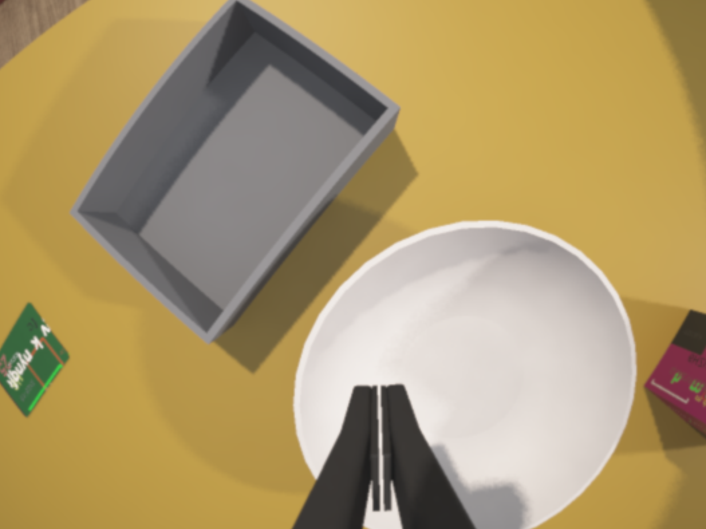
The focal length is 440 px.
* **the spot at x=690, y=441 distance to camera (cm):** 25.9
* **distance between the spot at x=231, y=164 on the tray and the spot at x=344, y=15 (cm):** 11.6
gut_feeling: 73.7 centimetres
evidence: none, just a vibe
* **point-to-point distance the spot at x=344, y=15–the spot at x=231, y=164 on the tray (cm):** 11.6
